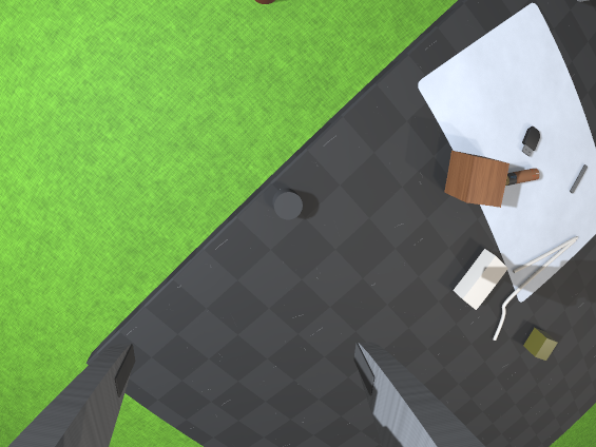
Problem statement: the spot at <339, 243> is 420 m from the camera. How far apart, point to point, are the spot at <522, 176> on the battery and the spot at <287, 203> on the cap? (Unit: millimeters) Around 280 millimetres
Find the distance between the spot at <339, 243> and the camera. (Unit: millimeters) About 424 millimetres, going by the photo. Is 420 m a typo?
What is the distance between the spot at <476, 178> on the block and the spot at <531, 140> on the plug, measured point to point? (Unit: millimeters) Around 120 millimetres
